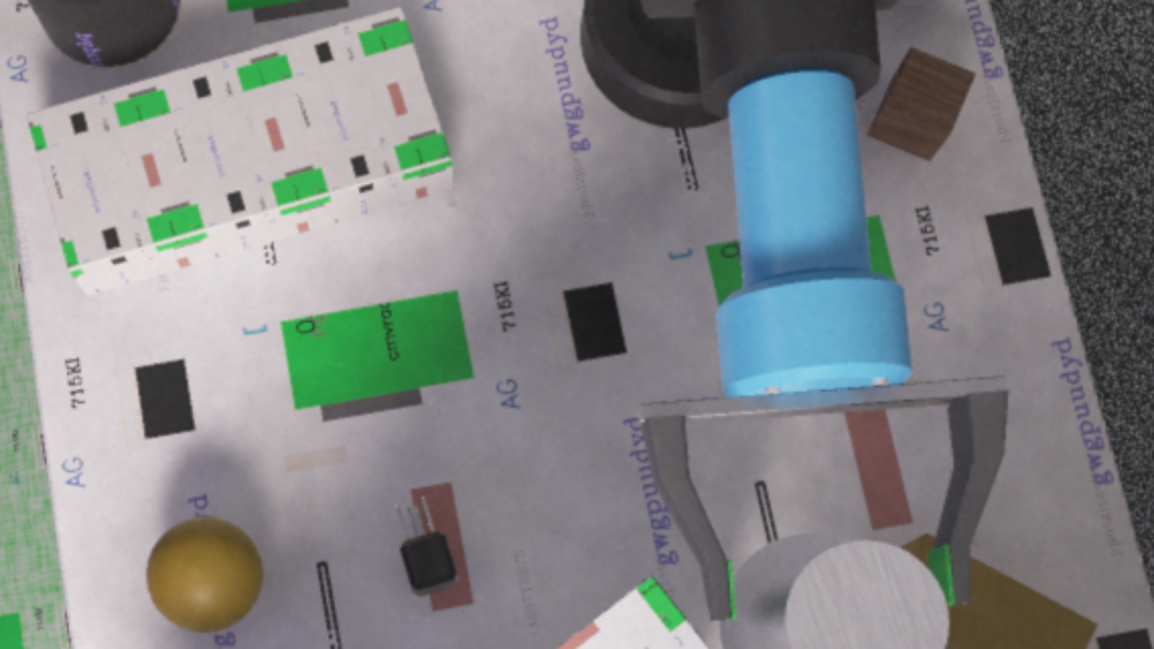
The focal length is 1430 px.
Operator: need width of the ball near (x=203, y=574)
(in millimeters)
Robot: That'd be about 52 mm.
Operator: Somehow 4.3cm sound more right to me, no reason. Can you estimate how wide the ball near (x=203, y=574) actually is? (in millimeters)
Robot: Maybe 52 mm.
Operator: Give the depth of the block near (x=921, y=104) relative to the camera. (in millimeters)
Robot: I'd say 702 mm.
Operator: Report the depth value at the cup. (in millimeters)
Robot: It's about 420 mm away.
